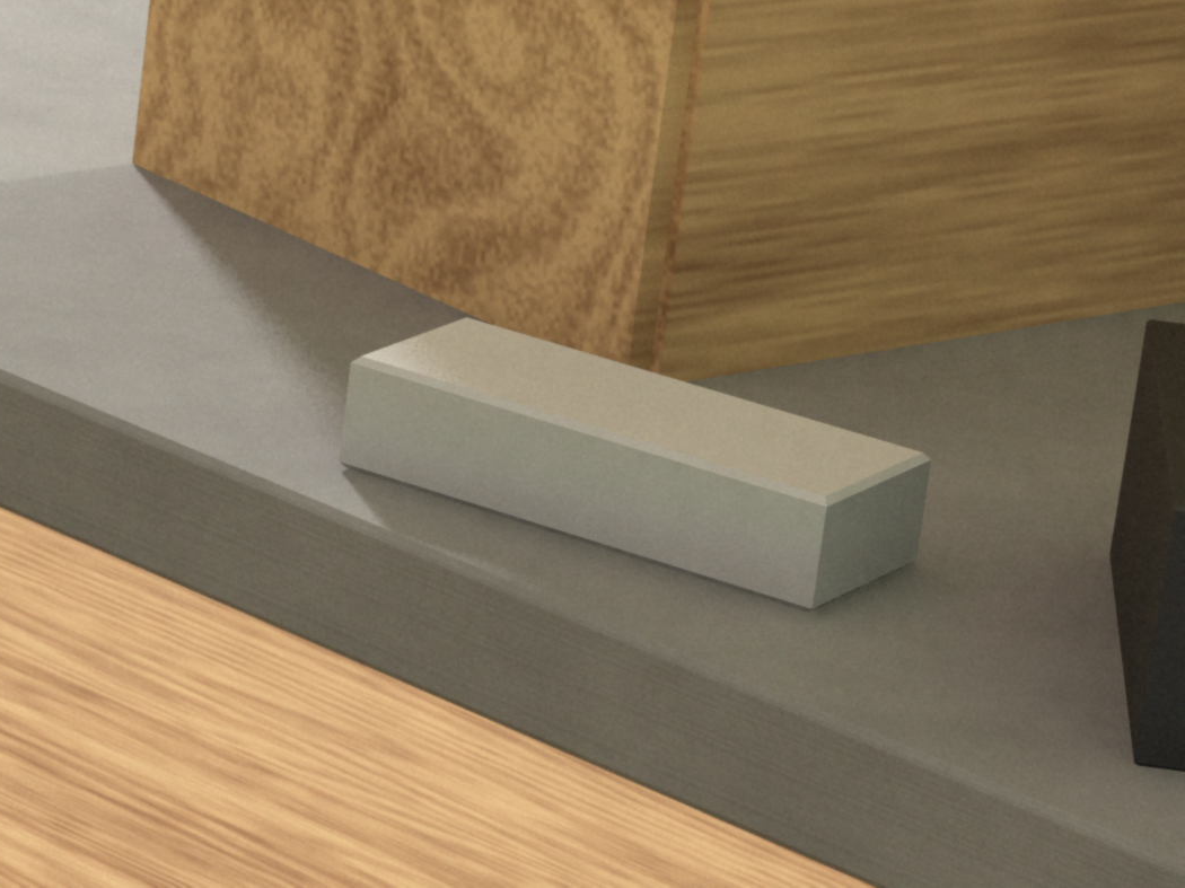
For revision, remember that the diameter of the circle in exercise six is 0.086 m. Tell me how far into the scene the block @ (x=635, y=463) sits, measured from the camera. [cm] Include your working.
Physical size ≈ 12.1 cm
Opposite edges: (348, 379), (918, 547)
Apparent size = √((918 - 348)² + (547 - 379)²) = 594 px
Focal length ≈ 6790 px
Distance = focal length · physical size / apparent size = 6790 · 12.1 / 594 = 138.3 cm
